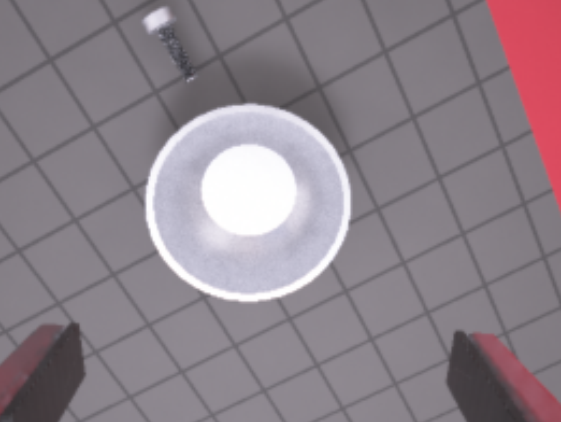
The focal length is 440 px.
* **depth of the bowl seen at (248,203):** 23.8 centimeters.
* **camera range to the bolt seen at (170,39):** 20.4 centimeters.
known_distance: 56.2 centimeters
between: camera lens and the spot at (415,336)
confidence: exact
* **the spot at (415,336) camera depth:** 56.2 centimeters.
